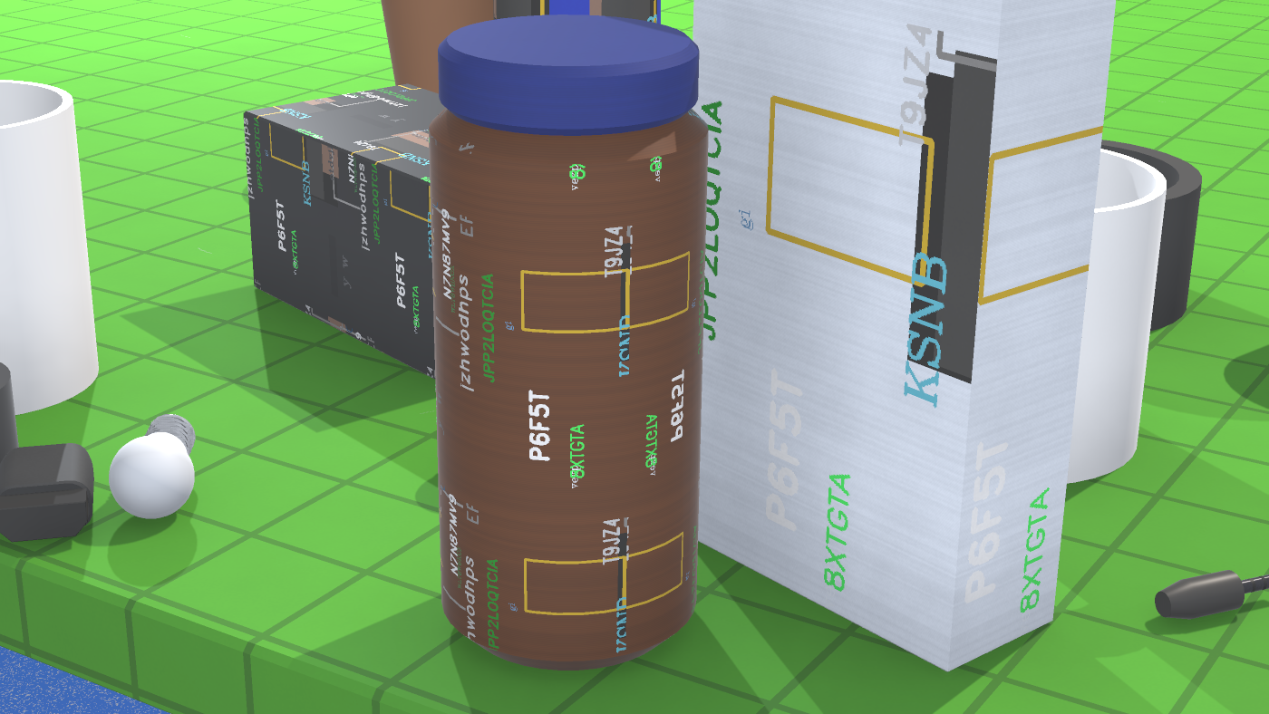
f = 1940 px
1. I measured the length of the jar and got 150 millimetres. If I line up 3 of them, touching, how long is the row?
That would be 450 millimetres.
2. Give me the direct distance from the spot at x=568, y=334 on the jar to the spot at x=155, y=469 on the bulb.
It comes to 153 millimetres.
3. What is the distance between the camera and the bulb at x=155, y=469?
514 millimetres from the camera.
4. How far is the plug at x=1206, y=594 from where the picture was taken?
477 millimetres from the camera.
